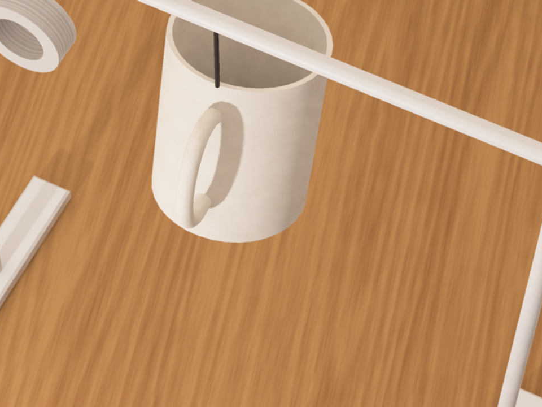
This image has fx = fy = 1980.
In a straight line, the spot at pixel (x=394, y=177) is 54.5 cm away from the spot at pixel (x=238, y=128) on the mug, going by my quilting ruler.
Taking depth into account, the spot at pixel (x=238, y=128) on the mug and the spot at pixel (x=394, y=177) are 54.5 cm apart.
